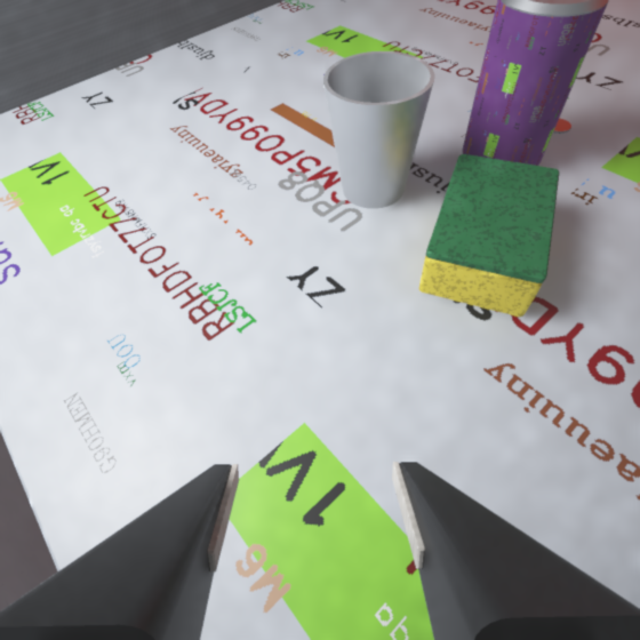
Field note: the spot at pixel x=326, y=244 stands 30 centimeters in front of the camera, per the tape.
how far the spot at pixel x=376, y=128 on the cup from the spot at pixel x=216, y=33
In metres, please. 0.412 metres
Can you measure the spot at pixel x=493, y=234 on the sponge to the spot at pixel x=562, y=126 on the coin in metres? Straight line: 0.203 metres.
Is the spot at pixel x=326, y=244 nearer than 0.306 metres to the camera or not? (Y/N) Y
